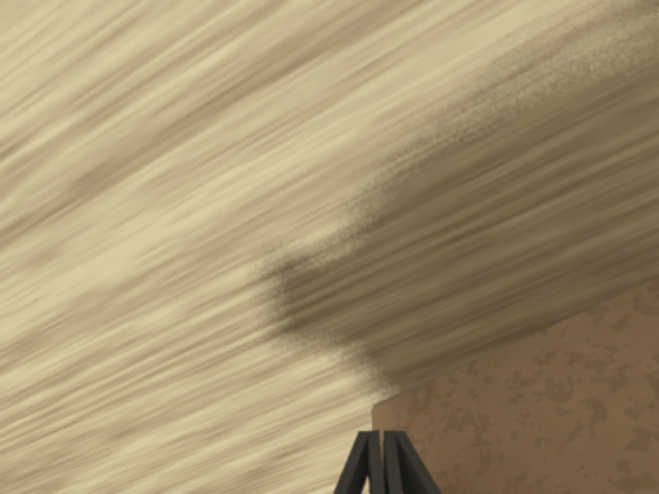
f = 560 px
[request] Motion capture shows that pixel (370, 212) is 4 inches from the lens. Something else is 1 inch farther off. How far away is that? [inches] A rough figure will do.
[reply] Going by the figure you gave, it's 5 inches.
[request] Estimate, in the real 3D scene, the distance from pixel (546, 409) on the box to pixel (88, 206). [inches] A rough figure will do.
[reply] It comes to 4 inches.
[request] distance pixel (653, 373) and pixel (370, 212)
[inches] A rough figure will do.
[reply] I get 2 inches.
